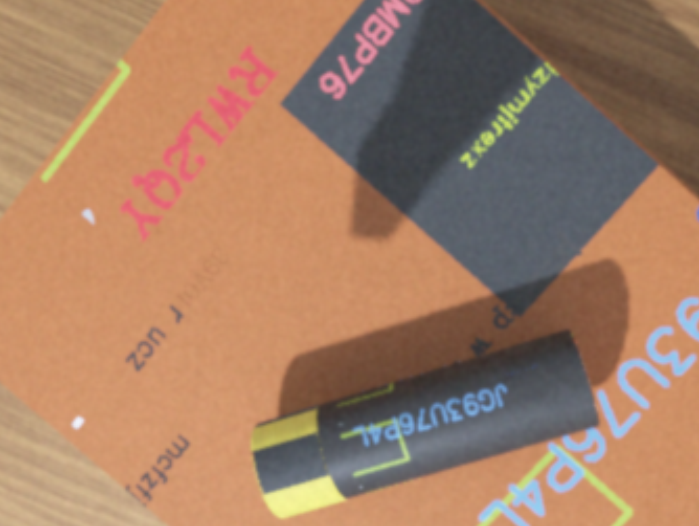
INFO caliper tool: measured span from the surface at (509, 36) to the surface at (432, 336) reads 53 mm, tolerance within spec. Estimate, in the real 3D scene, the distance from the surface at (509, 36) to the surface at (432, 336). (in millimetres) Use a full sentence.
Measured point to point, the surface at (509, 36) and the surface at (432, 336) are 53 mm apart.
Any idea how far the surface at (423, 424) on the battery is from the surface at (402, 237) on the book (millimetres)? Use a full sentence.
Between the surface at (423, 424) on the battery and the surface at (402, 237) on the book, the distance is 34 mm.
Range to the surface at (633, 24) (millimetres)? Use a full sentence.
The surface at (633, 24) sits 165 mm from the camera.
